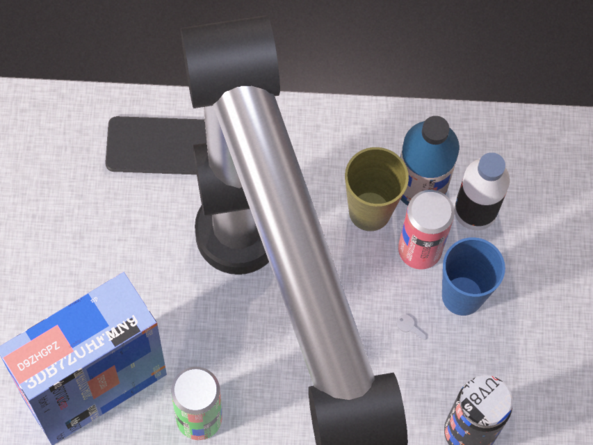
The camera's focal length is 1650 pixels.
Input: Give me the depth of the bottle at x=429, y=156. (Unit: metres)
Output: 1.87
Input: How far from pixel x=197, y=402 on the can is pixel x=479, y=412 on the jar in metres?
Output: 0.3
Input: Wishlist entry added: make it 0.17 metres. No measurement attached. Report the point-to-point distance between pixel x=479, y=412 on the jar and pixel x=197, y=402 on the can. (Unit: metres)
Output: 0.3
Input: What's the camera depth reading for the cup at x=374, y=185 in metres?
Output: 1.98
